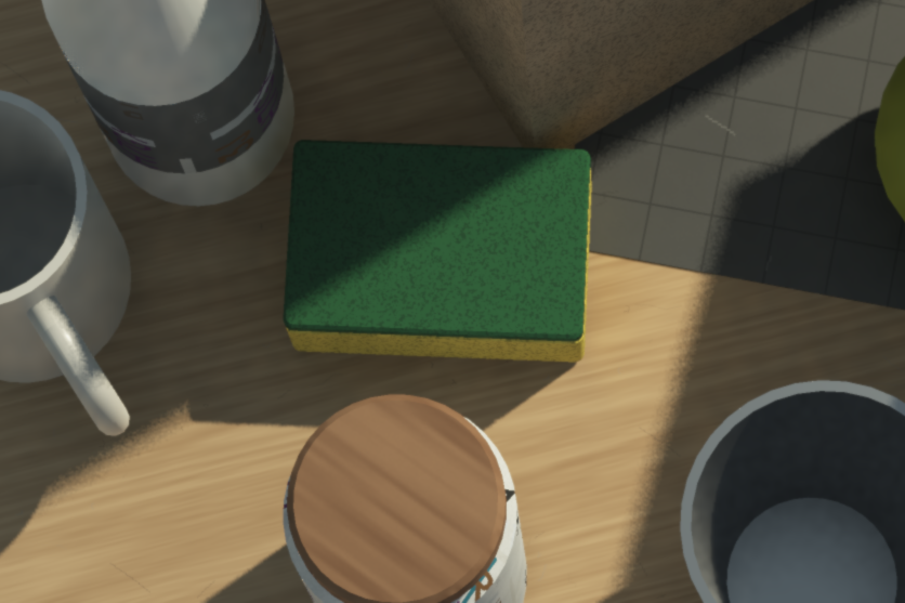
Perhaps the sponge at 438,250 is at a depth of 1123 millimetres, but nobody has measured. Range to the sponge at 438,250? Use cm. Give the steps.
Actual size ≈ 6.4 cm
Endpoints: (433, 355), (441, 145)
Apparent size = sqrt((441 - 433)^2 + (355 - 145)^2) = 210 px
Focal length ≈ 3970 px
Depth = focal length * actual size / apparent size = 3970 * 6.4 / 210 = 121.0 cm
